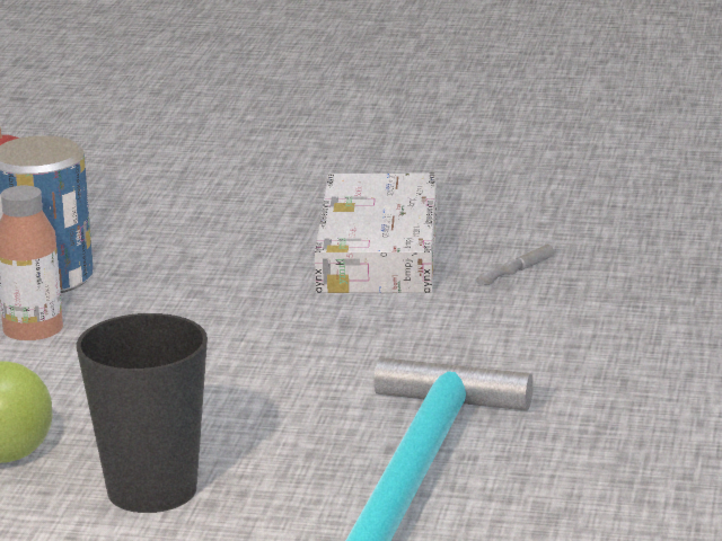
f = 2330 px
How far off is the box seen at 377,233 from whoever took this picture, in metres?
1.84 meters

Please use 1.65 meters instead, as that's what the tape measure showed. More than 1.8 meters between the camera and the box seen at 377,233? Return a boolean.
false

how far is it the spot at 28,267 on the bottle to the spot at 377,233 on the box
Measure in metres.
0.25 meters

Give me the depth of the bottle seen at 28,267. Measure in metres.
1.56 meters

